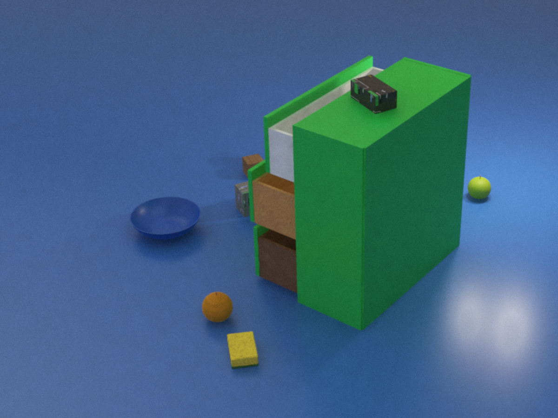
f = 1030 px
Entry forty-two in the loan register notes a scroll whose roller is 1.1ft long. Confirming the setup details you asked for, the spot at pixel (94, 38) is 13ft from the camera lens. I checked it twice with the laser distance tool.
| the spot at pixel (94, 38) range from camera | 13ft |
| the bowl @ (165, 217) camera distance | 9.3ft |
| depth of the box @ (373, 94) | 7.4ft |
